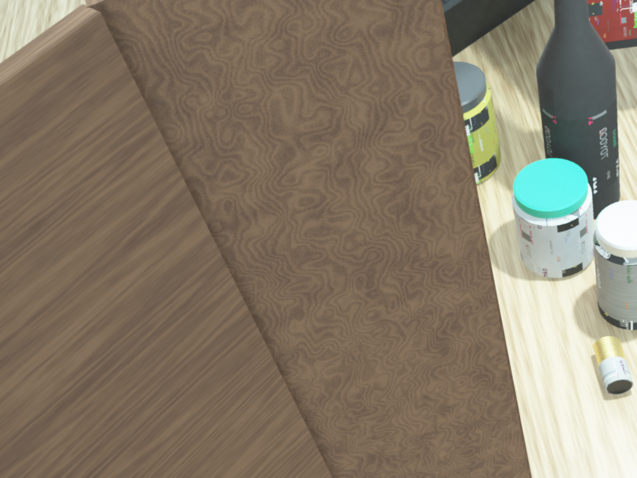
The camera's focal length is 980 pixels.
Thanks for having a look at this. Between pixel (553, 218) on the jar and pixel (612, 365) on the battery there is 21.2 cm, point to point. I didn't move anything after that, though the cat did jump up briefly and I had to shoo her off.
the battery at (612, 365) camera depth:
126.9 cm
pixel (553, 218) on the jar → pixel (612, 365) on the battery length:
21.2 cm
